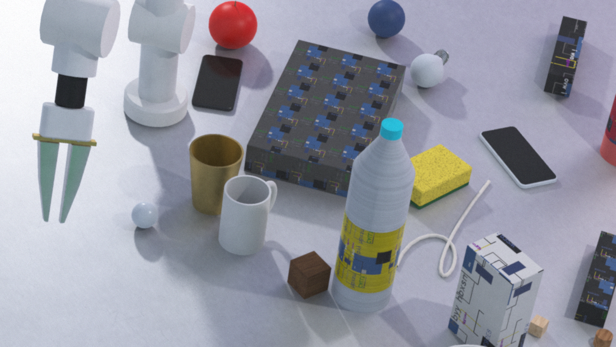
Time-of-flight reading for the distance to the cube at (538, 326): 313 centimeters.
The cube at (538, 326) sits 313 centimeters from the camera.
